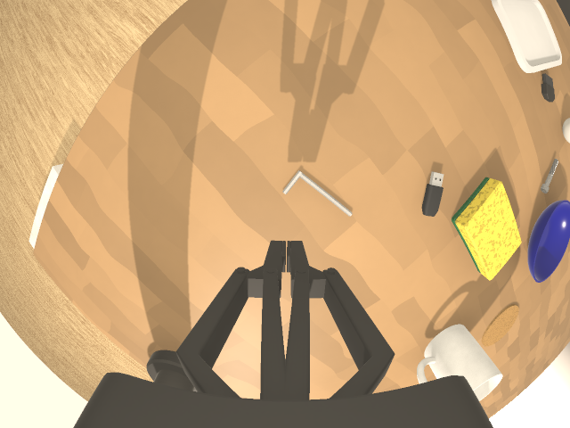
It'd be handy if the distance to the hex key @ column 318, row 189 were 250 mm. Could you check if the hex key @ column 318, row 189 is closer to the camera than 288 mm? yes
